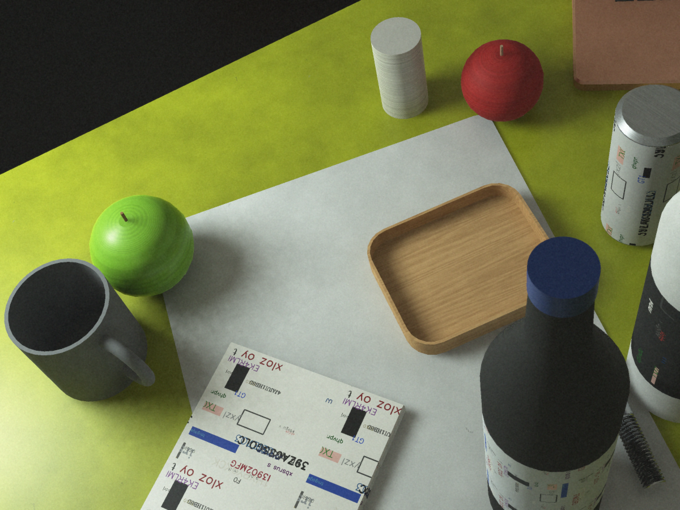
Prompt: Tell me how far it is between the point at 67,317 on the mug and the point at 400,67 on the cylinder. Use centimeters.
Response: 33.6 centimetres

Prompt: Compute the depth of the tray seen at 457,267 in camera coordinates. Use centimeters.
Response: 74.9 centimetres

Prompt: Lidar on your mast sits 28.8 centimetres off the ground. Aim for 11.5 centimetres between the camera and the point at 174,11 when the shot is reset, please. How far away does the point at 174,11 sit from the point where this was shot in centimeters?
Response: 233 centimetres

